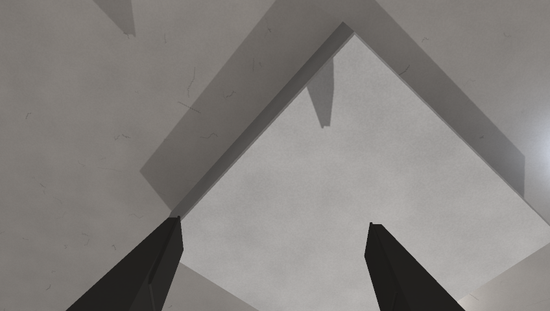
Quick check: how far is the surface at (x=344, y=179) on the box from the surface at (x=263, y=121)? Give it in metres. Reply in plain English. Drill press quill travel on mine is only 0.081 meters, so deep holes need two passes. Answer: It's about 0.045 meters.
